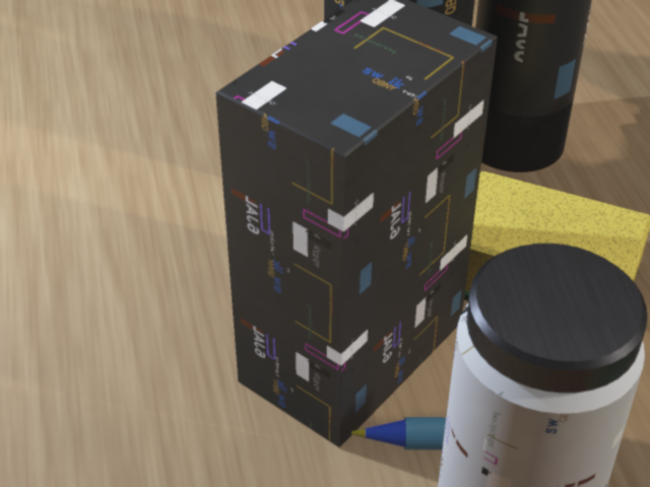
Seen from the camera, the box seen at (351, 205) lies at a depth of 16 in.
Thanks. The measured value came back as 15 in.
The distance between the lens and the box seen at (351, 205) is 15 in.
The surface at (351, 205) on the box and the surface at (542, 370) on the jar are 4 in apart.
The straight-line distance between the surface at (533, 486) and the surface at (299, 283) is 5 in.
